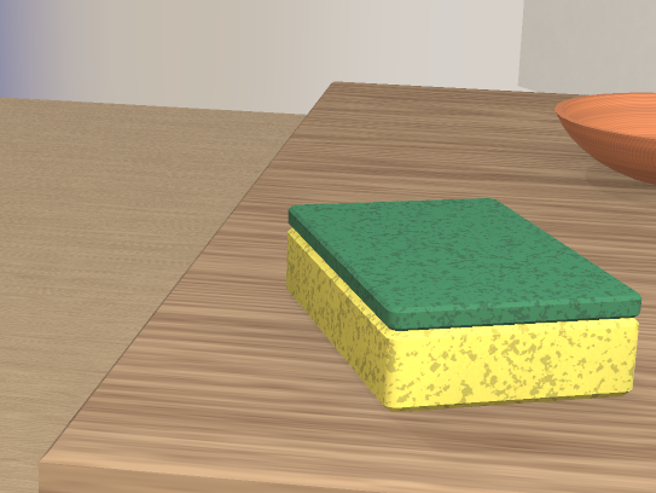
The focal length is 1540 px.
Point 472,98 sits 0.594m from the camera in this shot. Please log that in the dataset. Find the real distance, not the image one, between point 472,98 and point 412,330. About 0.329m
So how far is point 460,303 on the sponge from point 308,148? About 0.226m
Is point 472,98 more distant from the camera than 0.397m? Yes
